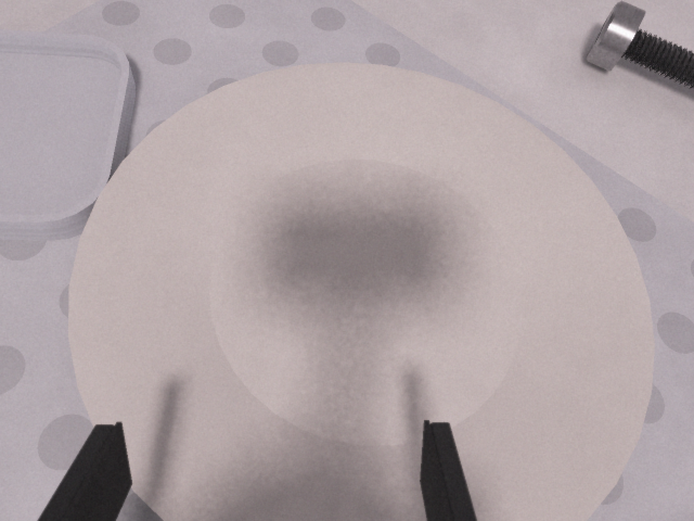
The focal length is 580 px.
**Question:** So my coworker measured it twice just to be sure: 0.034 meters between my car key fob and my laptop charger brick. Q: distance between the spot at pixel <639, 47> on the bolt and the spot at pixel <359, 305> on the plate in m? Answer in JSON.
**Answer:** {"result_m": 0.194}

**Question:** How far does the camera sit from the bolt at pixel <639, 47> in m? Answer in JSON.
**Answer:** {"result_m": 0.279}

